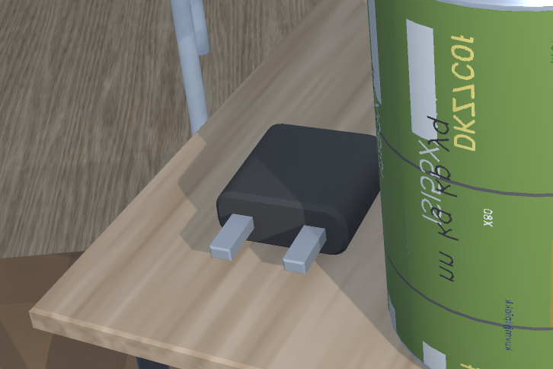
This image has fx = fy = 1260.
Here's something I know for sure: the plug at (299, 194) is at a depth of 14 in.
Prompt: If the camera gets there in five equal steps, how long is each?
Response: 2.8 in

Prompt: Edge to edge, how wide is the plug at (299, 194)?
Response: 1.6 in

